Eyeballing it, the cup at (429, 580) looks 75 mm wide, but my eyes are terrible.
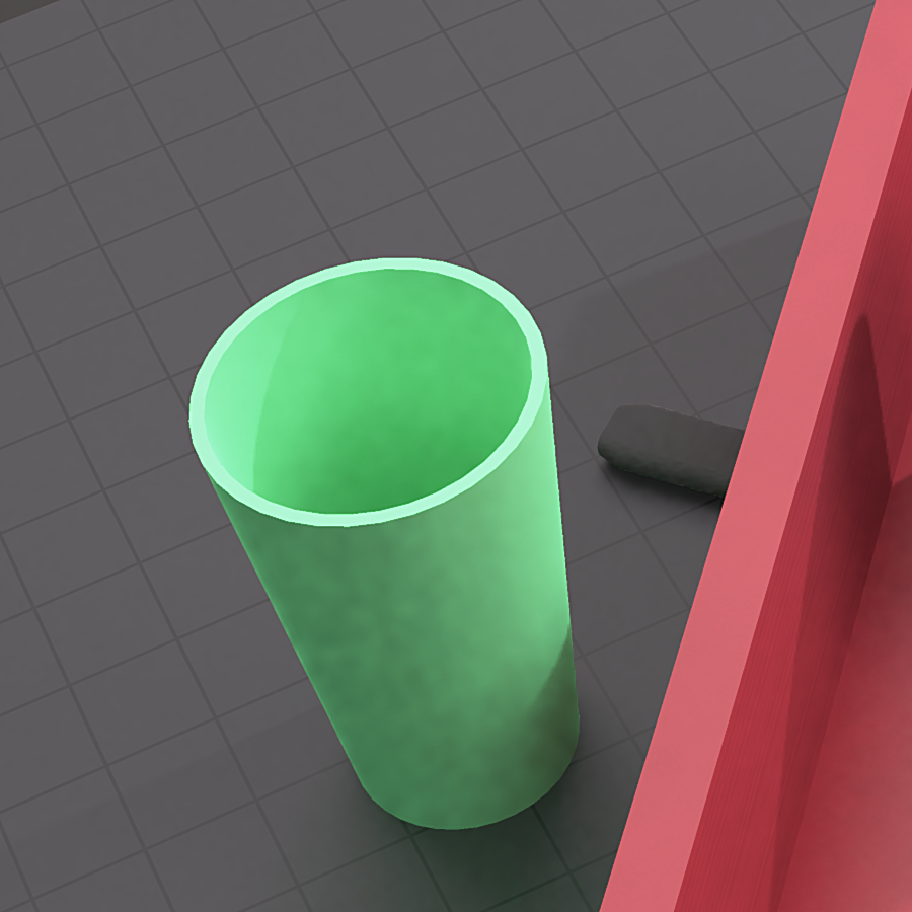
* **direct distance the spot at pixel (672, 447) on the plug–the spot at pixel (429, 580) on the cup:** 139 mm.
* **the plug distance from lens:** 882 mm.
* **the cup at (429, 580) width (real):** 65 mm.
